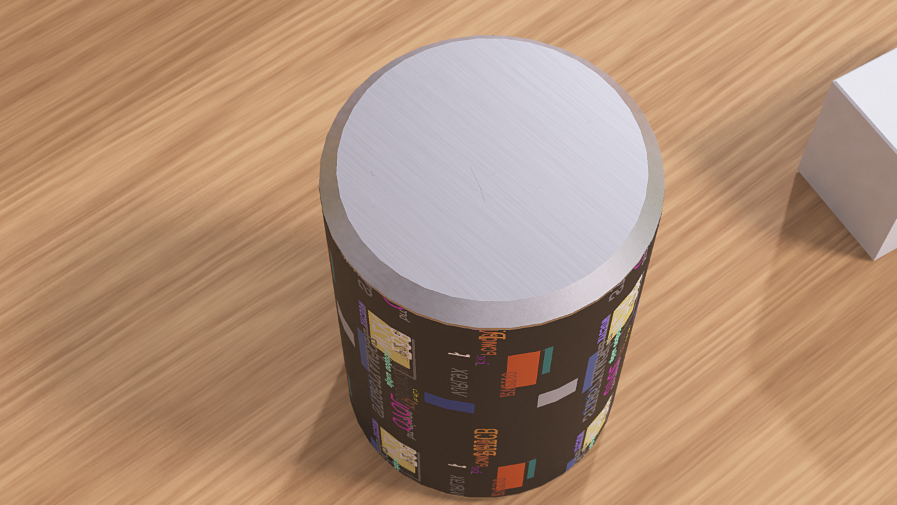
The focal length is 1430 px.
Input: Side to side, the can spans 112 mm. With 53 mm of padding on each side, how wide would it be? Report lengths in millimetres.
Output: 218
